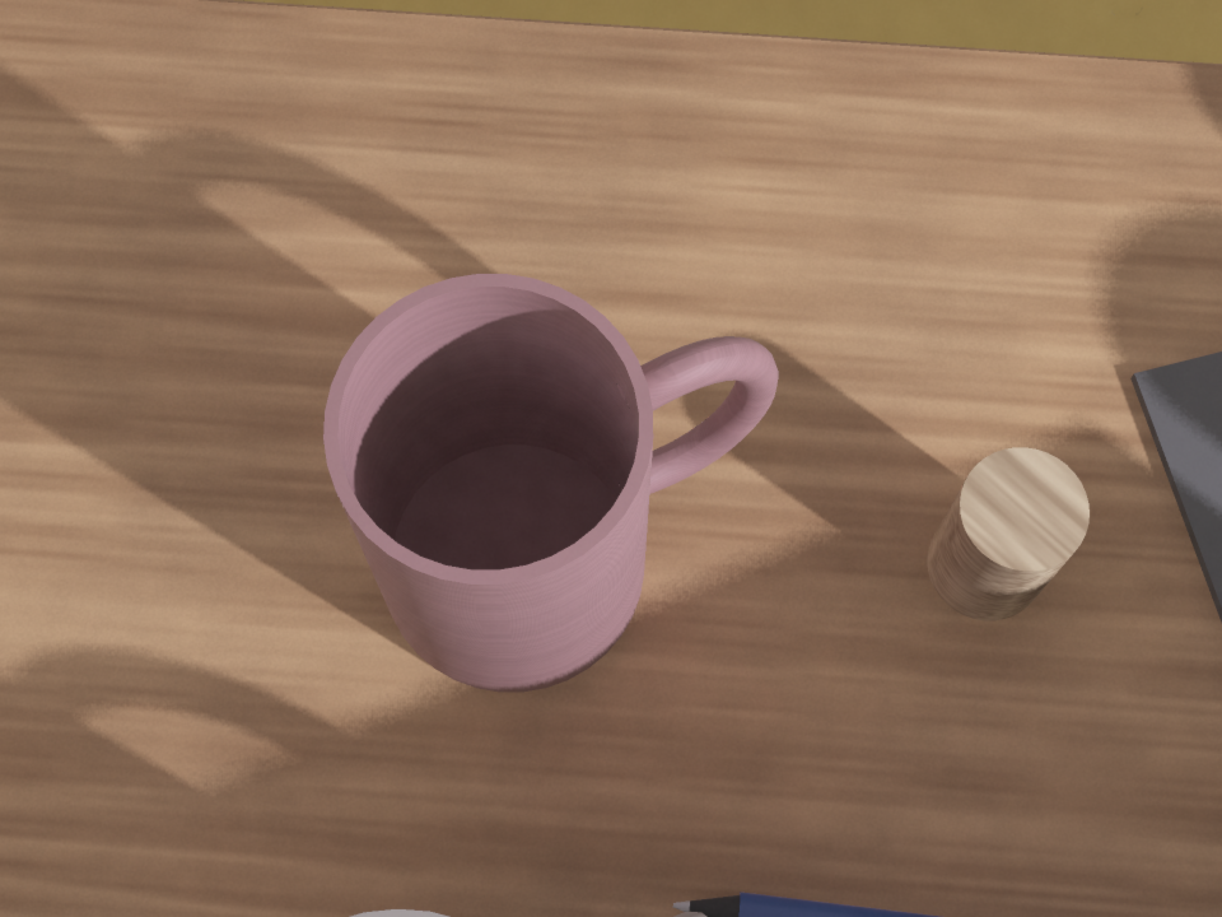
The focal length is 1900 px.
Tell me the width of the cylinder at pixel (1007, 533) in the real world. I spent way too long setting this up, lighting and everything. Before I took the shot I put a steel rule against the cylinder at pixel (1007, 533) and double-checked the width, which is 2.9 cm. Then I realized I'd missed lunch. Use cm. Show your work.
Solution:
Physical span = 2.9 cm (given)
There's nothing to calculate: the width is 2.9 cm.
